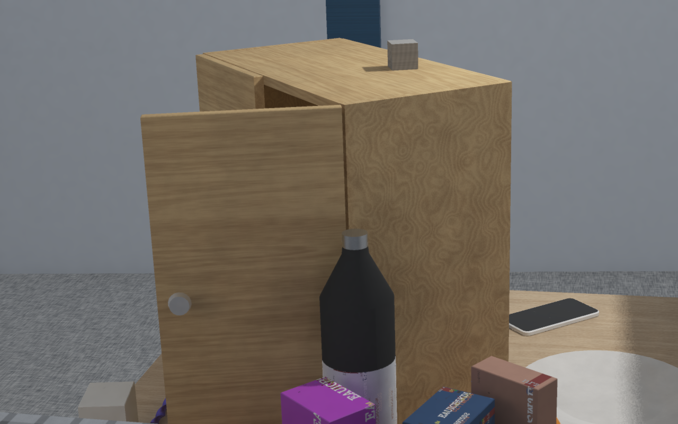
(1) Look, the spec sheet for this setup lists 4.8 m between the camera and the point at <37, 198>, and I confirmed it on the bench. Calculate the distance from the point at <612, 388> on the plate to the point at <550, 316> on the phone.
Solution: 0.27 m
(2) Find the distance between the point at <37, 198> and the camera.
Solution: 4.8 m
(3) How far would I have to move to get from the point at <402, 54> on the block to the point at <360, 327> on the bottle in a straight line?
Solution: 0.45 m
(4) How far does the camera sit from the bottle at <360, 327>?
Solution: 1.35 m
